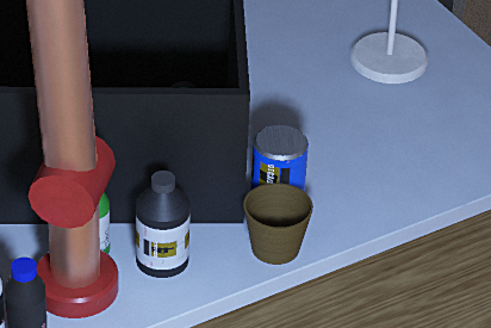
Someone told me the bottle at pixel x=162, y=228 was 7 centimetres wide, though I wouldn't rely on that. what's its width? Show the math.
Depth ≈ 217.5 cm
Opposite edges: (136, 224), (188, 224)
Apparent size = 188 − 136 = 52 px
Focal length ≈ 1700 px
Real size = depth × apparent size / focal length = 217.5 × 52 / 1700 = 6.7 cm
